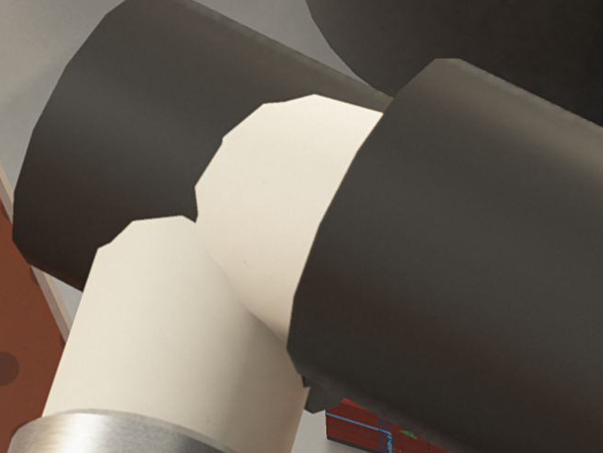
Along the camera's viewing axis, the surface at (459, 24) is 101.6 cm out.
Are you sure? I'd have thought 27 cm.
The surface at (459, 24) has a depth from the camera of 101.6 cm.
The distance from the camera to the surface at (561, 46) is 102.2 cm.
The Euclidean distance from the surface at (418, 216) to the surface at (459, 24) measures 44.8 cm.
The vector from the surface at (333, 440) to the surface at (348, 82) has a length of 34.9 cm.
